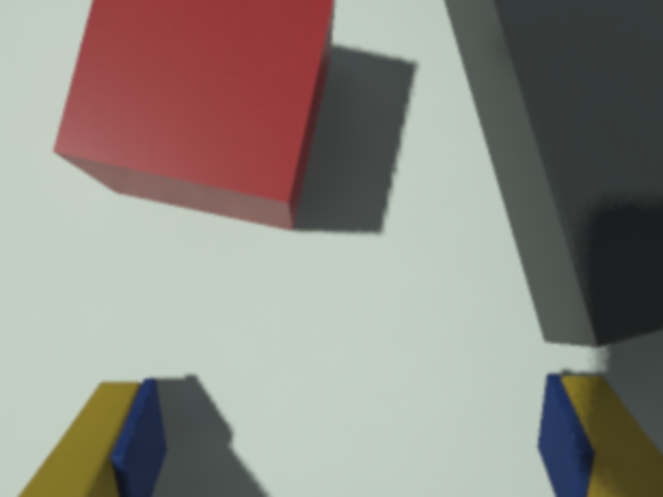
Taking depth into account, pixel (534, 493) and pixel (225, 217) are 7 centimetres apart.
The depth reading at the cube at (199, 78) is 10 centimetres.
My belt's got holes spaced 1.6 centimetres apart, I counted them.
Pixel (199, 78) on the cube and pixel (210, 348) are 5 centimetres apart.
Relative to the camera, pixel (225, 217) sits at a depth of 13 centimetres.
